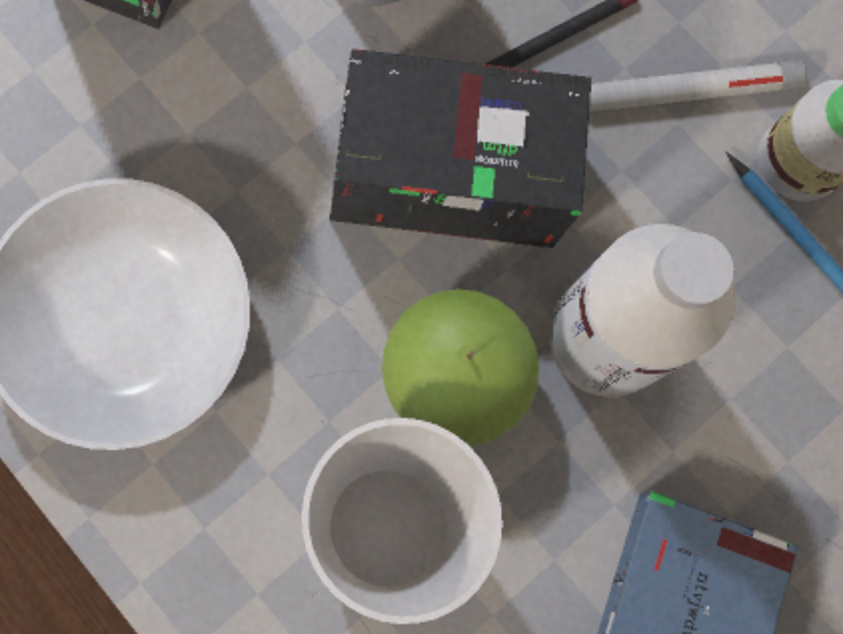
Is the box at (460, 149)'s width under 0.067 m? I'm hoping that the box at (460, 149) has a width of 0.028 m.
no
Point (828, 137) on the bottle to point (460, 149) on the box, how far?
0.181 m
